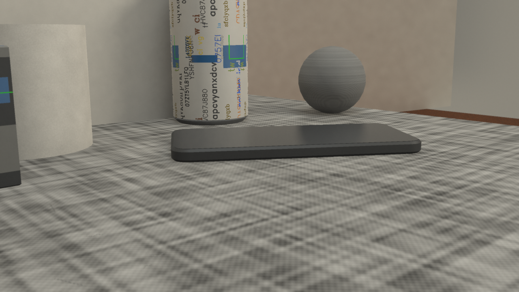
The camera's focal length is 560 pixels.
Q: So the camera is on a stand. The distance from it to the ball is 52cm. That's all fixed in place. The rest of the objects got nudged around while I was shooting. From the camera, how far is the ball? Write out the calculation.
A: Distance from the camera = 52.0 cm (given)
So the depth is 52.0 cm.
